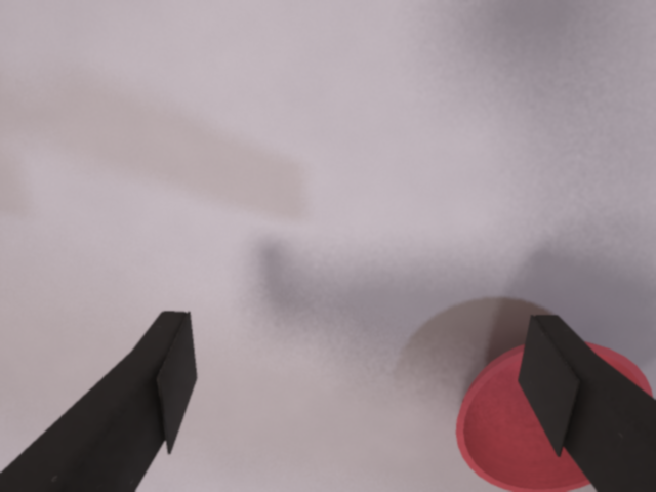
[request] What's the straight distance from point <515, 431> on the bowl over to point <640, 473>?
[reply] About 14.2 centimeters
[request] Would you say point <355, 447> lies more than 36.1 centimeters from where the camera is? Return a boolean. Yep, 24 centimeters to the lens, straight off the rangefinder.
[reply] False
